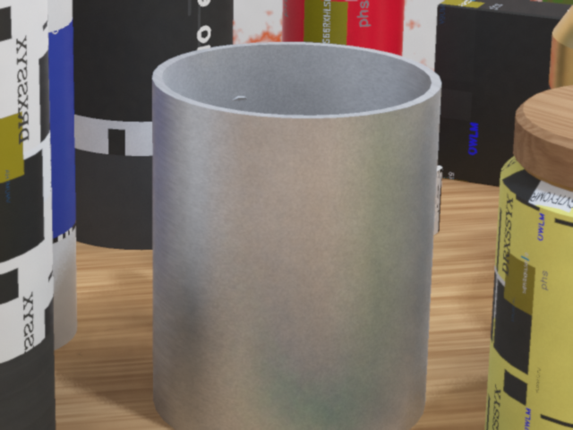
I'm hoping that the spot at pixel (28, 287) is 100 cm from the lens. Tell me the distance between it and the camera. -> Roughly 56.5 cm
